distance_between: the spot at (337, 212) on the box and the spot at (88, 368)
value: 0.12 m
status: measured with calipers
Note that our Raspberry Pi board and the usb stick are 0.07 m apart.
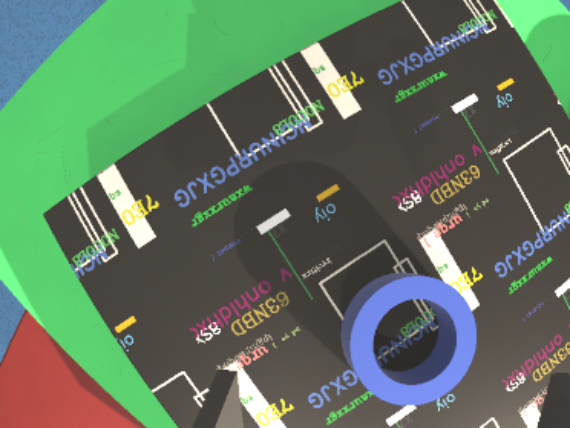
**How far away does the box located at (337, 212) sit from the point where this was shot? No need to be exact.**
0.14 m from the camera.

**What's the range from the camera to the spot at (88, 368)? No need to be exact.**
0.17 m.

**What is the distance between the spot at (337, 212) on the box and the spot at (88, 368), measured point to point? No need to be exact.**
Straight line: 0.12 m.

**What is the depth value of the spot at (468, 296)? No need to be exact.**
The camera is 0.14 m from the spot at (468, 296).

